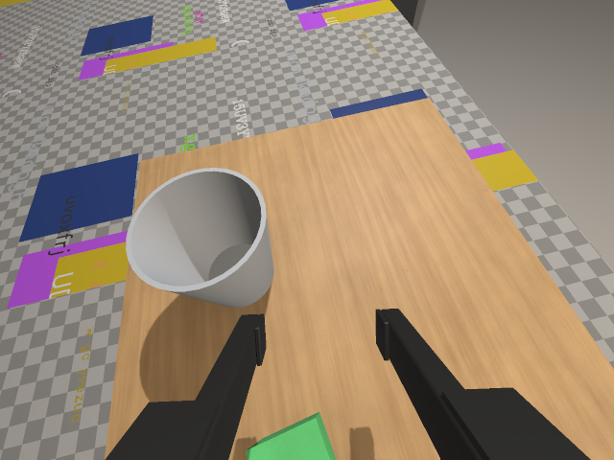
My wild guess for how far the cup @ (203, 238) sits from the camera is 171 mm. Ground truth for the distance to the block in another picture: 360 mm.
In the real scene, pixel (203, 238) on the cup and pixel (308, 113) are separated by 203 mm, point to point.
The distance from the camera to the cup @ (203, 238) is 227 mm.
